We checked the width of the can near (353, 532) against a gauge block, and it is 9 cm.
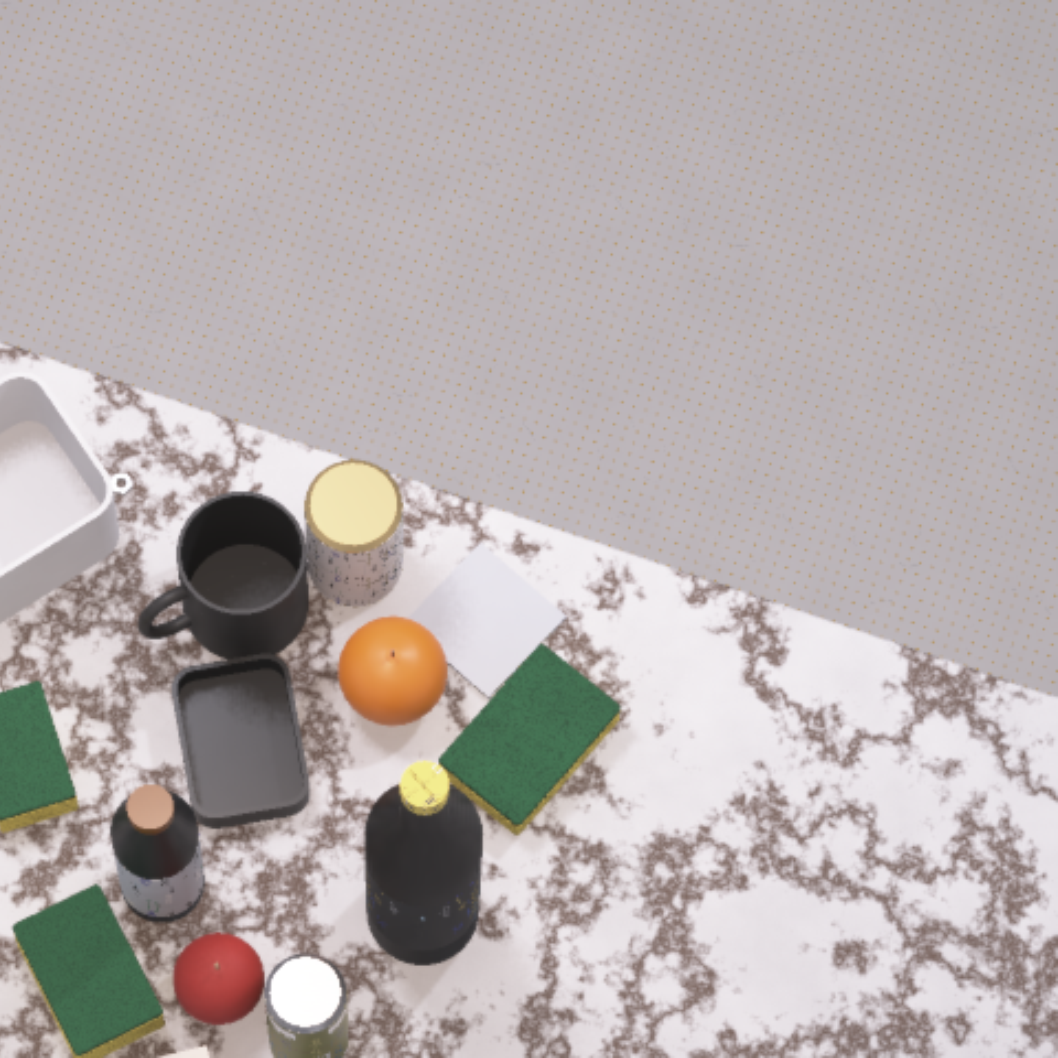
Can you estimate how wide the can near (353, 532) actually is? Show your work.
Actual span ≈ 9.0 cm (given)
There's nothing to calculate: the width is 9.0 cm.
